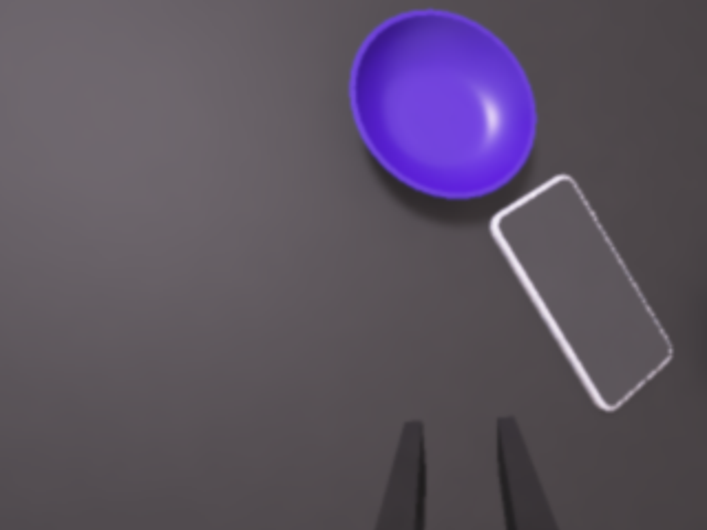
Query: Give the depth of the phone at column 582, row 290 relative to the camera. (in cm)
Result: 34.2 cm or so.
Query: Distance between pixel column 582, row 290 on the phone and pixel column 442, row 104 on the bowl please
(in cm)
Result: Straight line: 16.2 cm.
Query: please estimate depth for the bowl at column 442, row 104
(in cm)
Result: Roughly 35.2 cm.
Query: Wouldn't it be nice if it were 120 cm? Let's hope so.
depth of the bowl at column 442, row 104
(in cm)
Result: Depth: 35.2 cm.
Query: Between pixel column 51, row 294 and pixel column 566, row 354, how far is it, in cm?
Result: Straight line: 30.9 cm.
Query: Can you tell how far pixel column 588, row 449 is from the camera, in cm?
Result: About 33.3 cm from the camera.
